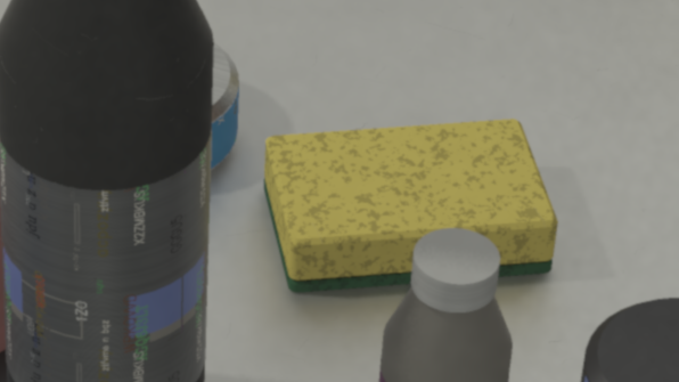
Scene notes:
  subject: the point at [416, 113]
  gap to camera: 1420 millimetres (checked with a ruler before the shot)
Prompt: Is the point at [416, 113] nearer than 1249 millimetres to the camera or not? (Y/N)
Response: N

